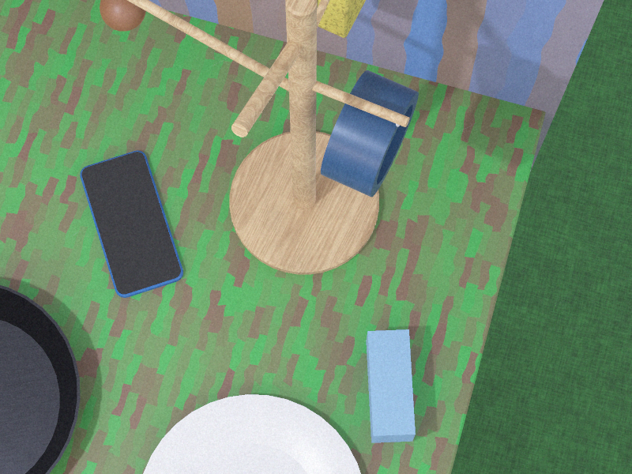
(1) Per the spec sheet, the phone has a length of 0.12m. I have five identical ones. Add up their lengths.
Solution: It works out to 0.6m.
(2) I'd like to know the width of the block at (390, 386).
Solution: 0.03m wide.
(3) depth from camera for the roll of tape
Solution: Depth: 0.95m.
